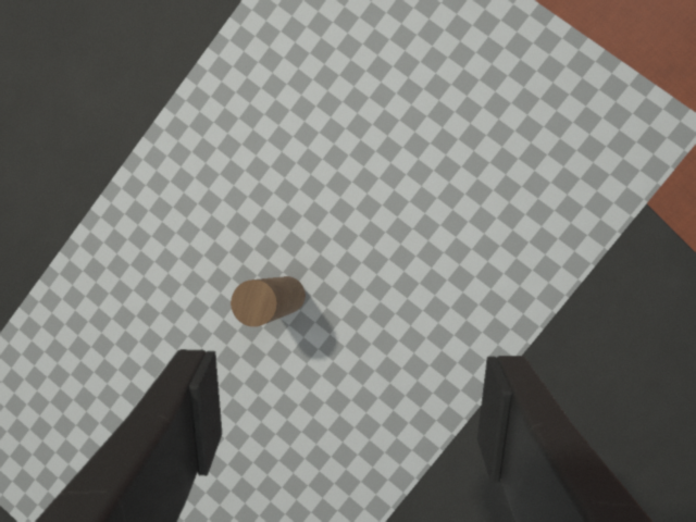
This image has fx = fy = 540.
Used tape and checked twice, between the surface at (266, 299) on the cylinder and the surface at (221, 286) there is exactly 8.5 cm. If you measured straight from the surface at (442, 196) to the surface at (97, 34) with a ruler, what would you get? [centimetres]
24.6 cm
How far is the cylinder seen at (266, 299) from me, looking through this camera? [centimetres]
26.6 cm
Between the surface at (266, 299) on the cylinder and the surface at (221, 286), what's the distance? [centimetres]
8.5 cm
